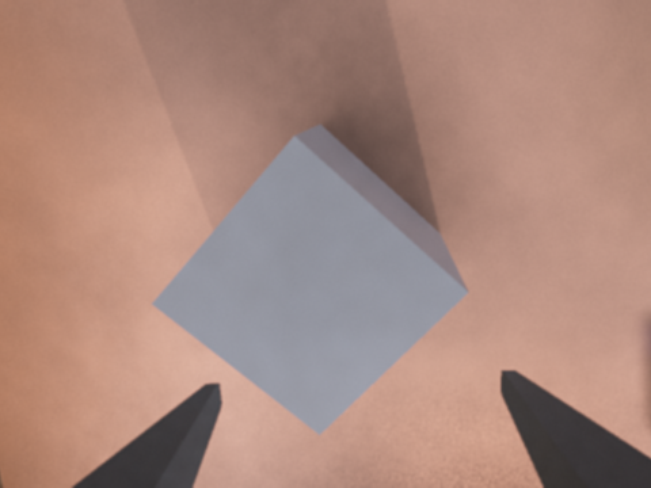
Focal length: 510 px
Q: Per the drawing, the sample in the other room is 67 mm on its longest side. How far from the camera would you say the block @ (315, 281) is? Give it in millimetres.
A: 128 mm
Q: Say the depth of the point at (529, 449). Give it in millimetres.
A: 95 mm
